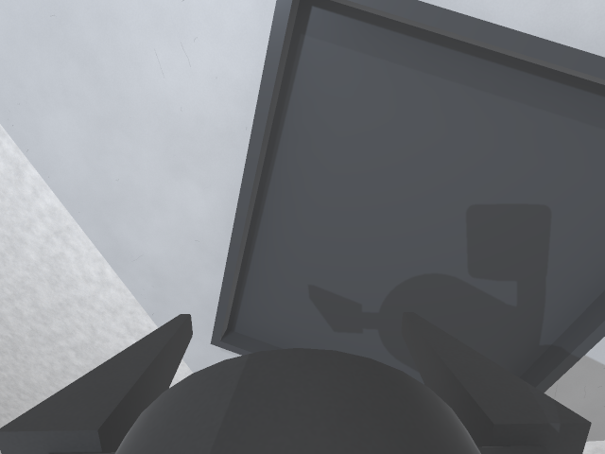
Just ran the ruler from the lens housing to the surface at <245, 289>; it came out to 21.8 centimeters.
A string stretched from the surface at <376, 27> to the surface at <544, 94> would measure 7.9 centimeters.
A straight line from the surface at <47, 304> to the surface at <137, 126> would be 171.5 centimeters long.
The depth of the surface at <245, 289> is 21.8 centimeters.
